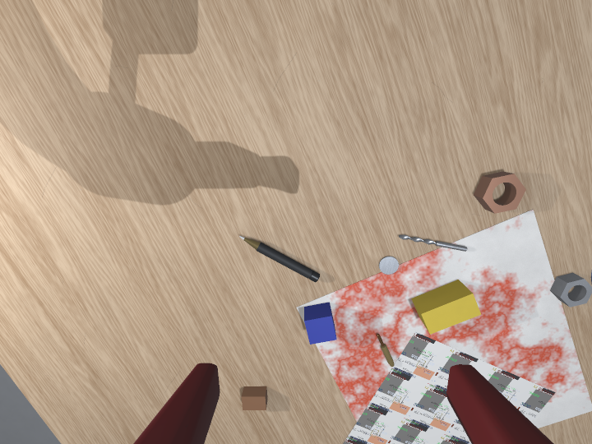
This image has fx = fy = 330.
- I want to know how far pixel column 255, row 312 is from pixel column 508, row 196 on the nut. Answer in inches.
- Straight line: 12.6 inches.
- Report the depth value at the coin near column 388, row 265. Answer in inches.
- Roughly 15.2 inches.
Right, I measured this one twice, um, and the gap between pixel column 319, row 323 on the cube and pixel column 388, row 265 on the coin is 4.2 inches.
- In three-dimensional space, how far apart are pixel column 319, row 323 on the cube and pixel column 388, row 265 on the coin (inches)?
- It comes to 4.2 inches.
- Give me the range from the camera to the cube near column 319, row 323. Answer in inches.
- Depth: 14.9 inches.
